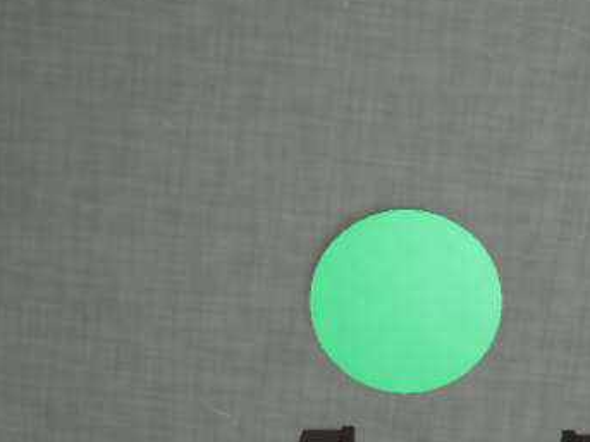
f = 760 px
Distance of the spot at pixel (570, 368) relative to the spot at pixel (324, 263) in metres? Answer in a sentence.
They're about 0.137m apart.
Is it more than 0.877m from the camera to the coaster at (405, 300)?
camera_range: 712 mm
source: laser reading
no
